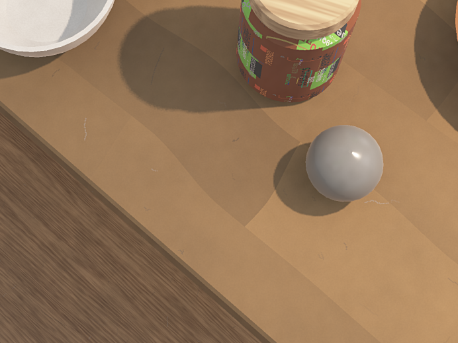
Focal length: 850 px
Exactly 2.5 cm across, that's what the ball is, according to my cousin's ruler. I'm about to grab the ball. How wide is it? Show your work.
Actual size = 2.5 cm (your figure)
There's nothing to calculate: the width is 2.5 cm.
